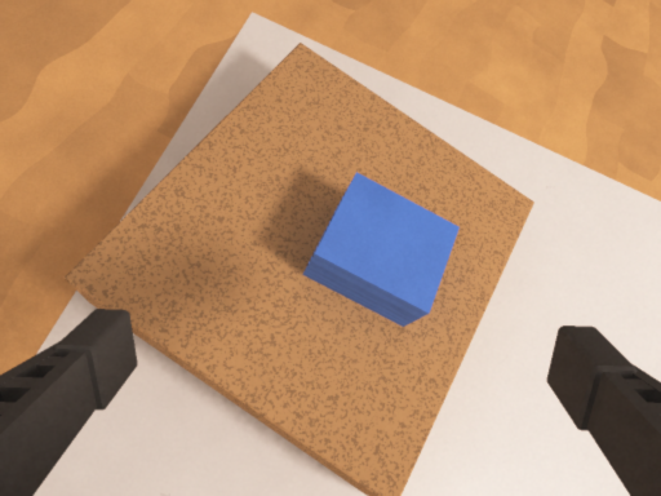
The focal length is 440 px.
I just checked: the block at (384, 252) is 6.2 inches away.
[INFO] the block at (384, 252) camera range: 6.2 inches
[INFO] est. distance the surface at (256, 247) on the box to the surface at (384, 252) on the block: 2 inches
